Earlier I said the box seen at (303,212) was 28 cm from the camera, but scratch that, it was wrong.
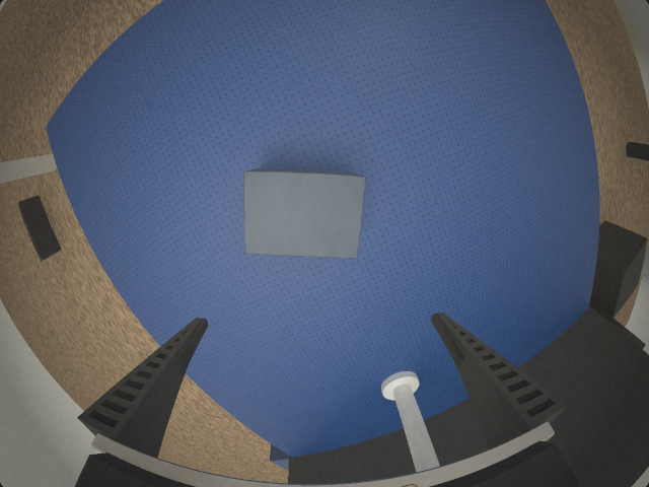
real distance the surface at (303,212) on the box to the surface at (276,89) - 19.1 cm
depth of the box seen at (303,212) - 27.6 cm
